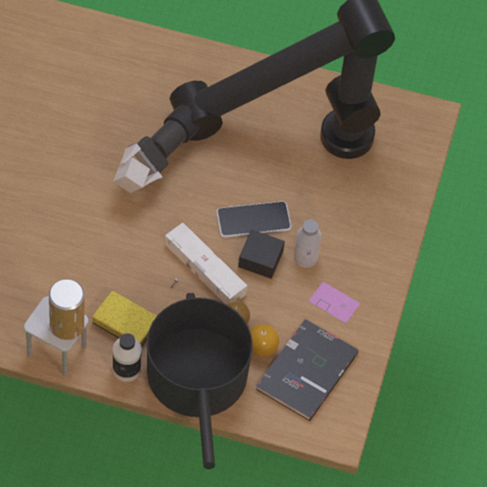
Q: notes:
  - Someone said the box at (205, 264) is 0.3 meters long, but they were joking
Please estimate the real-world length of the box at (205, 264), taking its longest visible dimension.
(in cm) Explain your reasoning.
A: Distance from the camera ≈ 449.6 cm
Opposite edges: (172, 231), (239, 298)
Span in the image = √((239 - 172)² + (298 - 231)²) = 95 px
Focal length ≈ 2290 px
True span = distance from the camera · span in the image / focal length = 449.6 · 95 / 2290 = 18.7 cm
